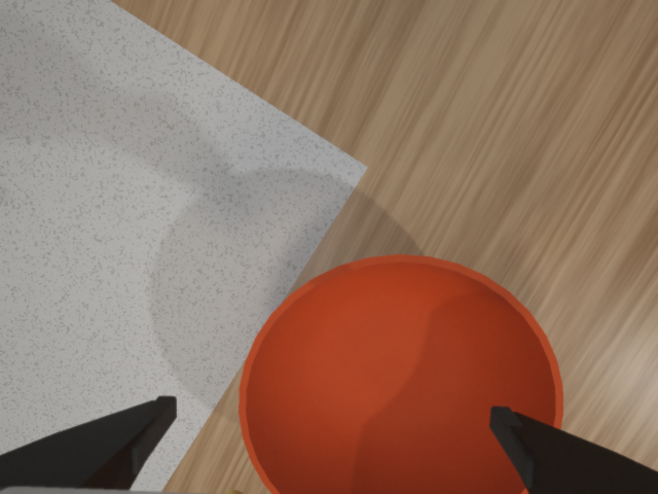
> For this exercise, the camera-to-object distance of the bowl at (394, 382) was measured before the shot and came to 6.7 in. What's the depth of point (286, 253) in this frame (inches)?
6.5 in.
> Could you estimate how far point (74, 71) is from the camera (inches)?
6.2 in.
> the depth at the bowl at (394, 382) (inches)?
6.7 in.
